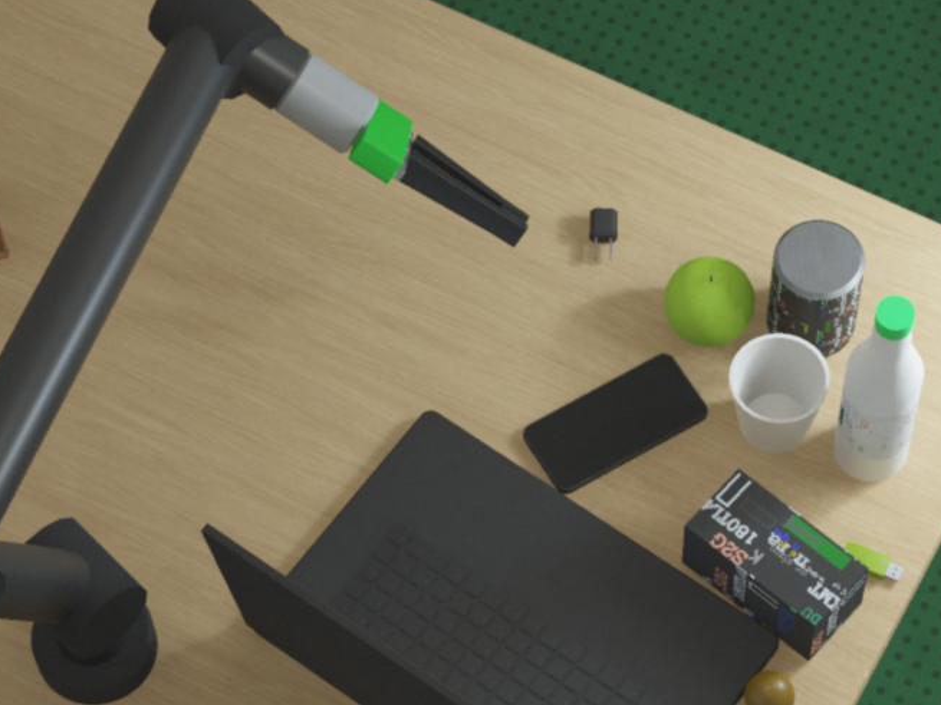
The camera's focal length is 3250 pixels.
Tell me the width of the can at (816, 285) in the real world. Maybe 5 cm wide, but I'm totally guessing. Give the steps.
Distance from the camera ≈ 259.5 cm
Edge pixels: (770, 280), (860, 295)
Size in pixels = sqrt((860 - 770)^2 + (295 - 280)^2) = 91 px
True size = distance from the camera * size in pixels / focal length = 259.5 * 91 / 3250 = 7.3 cm
